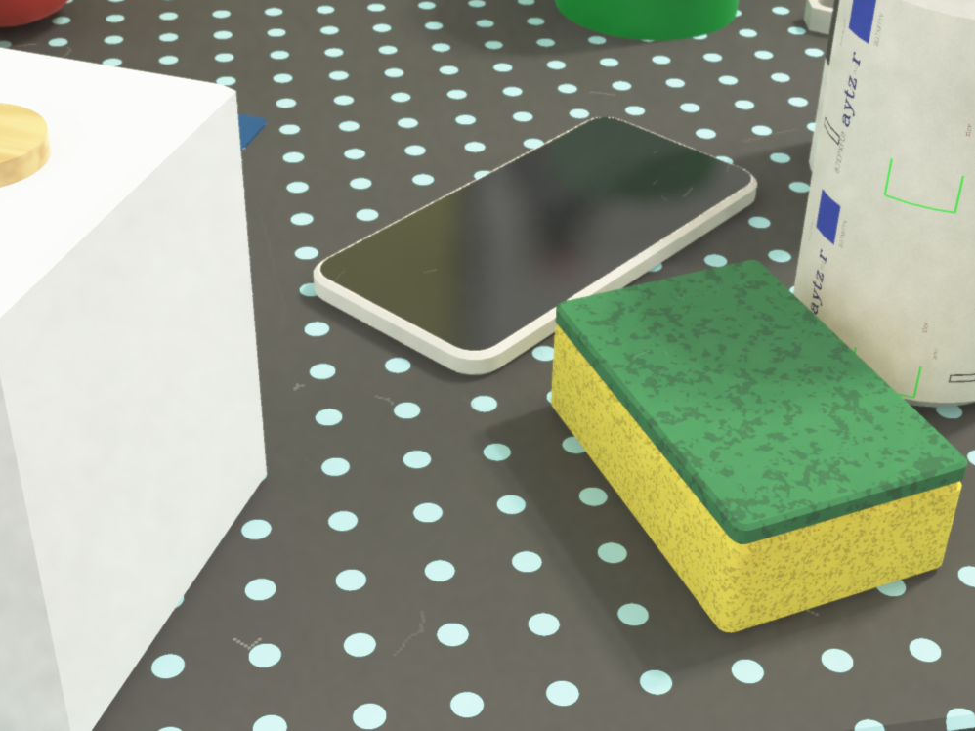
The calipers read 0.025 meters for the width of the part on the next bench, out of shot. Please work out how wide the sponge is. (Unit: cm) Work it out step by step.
Depth ≈ 38.4 cm
Edges: (637, 518), (856, 354)
Apparent size = √((856 - 637)² + (518 - 354)²) = 274 px
Focal length ≈ 1550 px
Real size = depth × apparent size / focal length = 38.4 × 274 / 1550 = 6.8 cm
